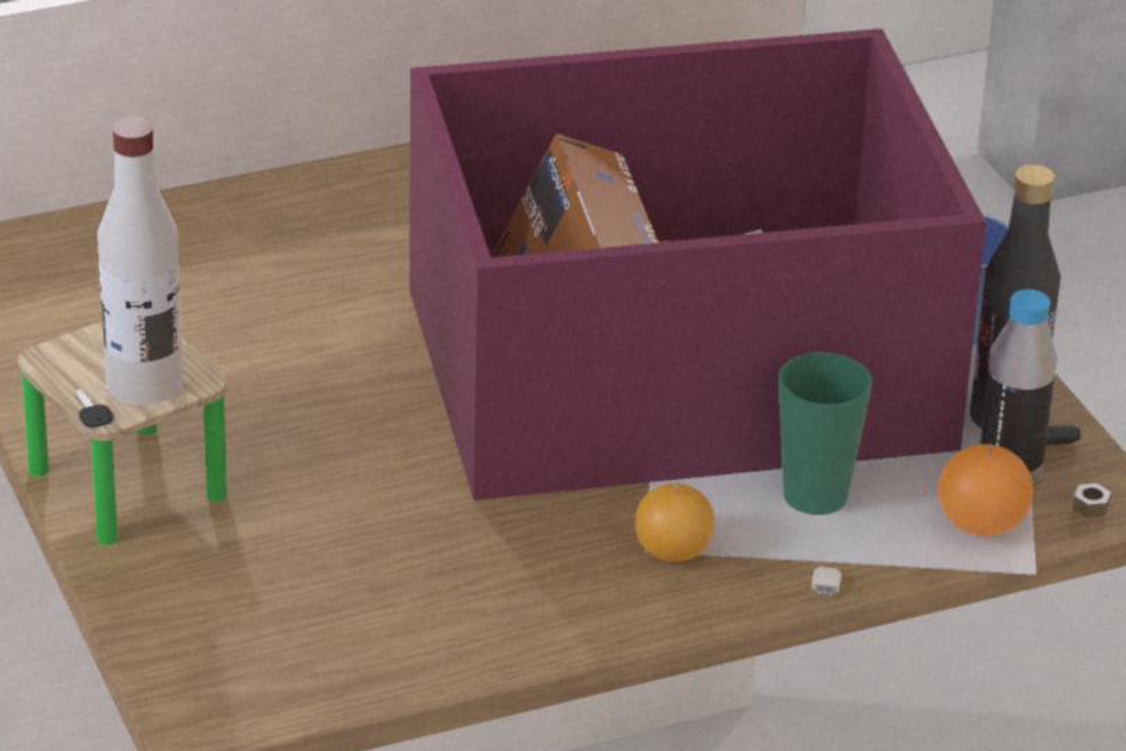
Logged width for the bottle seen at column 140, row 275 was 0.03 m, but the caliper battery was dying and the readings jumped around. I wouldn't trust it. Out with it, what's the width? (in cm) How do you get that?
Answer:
Distance ≈ 282.9 cm
Edges: (99, 262), (178, 258)
Size in the image = √((178 − 99)² + (262 − 258)²) = 79 px
Focal length ≈ 3770 px
Actual size = distance × size in the image ÷ focal length = 282.9 × 79 ÷ 3770 = 5.9 cm
